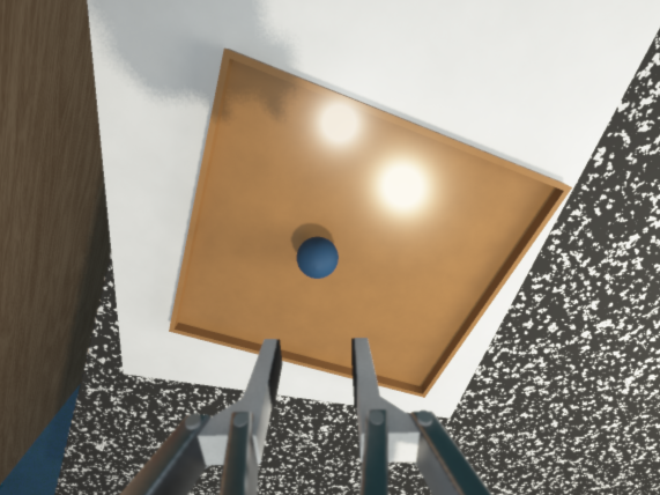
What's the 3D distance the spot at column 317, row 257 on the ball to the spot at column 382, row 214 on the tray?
7.6 cm
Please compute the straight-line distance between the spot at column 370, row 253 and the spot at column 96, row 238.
98.3 cm
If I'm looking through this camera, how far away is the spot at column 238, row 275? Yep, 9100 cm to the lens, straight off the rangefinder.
About 36.6 cm, going by the photo. Is 9100 cm a typo?
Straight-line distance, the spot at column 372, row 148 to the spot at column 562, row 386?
39.8 cm
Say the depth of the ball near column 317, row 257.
31.1 cm
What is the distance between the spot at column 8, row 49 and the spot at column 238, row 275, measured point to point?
48.7 cm
